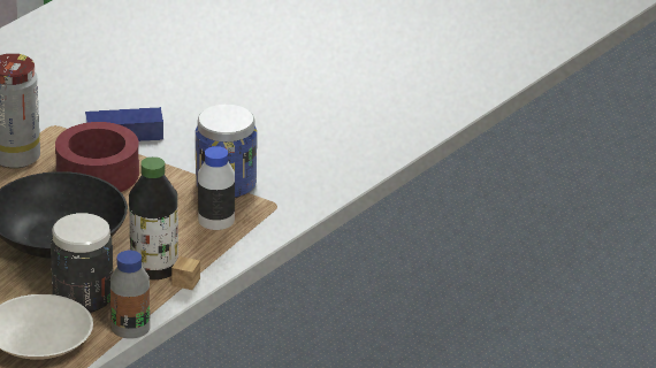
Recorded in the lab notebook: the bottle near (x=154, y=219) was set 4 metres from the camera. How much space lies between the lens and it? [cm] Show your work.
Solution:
Distance: about 400.0 cm (your figure)
Answer: 400.0 cm
